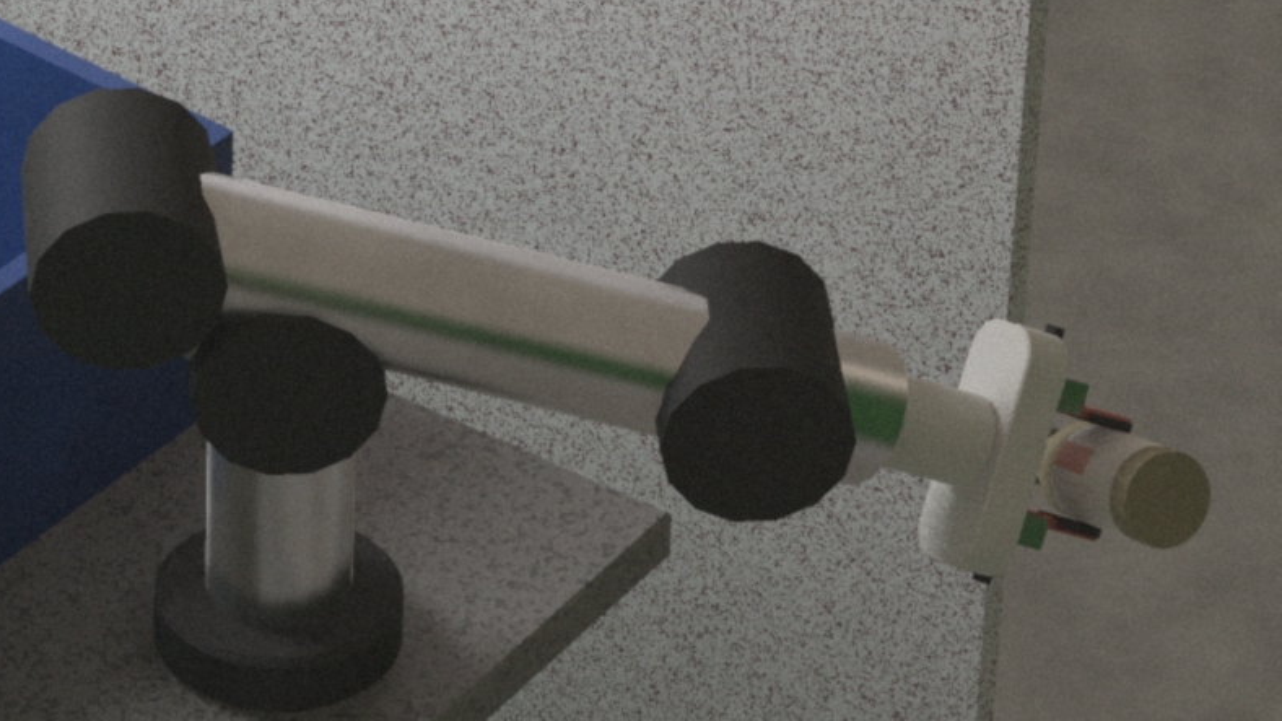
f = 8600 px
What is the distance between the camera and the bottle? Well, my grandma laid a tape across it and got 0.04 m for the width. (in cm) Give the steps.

Real size = 4.0 cm, as given
Edges: (1108, 529), (1140, 437)
Size in pixels = √((1140 - 1108)² + (529 - 437)²) = 97 px
Distance from the camera = focal length × real size / size in pixels = 8600 × 4.0 / 97 = 354.6 cm
